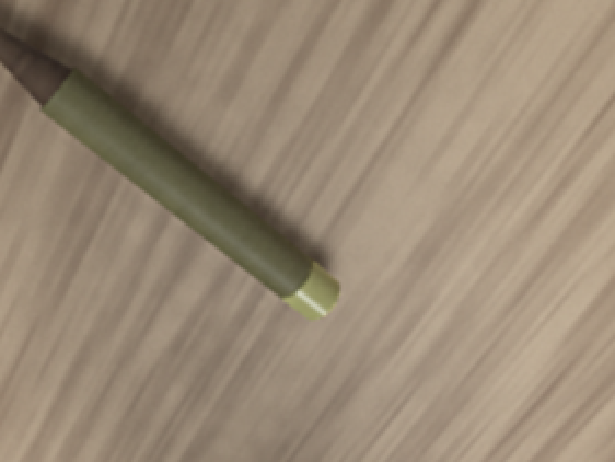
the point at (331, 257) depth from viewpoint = 0.211 m
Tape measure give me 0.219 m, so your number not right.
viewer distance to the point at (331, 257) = 0.219 m
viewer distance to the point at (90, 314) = 0.218 m
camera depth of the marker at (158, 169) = 0.184 m
